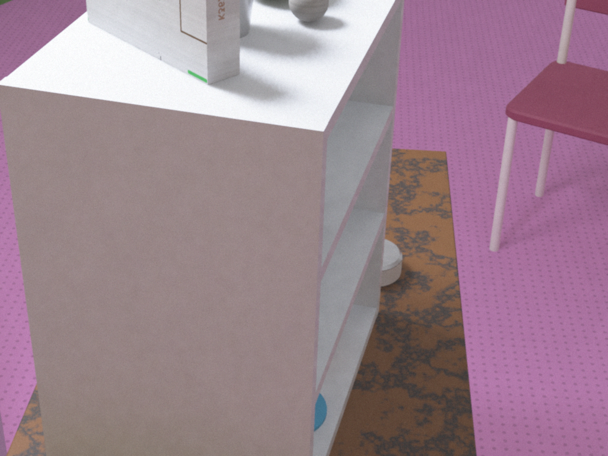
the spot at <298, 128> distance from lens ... 34.4 inches.
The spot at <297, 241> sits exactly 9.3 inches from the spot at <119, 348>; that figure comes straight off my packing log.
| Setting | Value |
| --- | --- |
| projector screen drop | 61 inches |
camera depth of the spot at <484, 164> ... 143.5 inches.
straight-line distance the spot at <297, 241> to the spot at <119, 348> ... 9.3 inches.
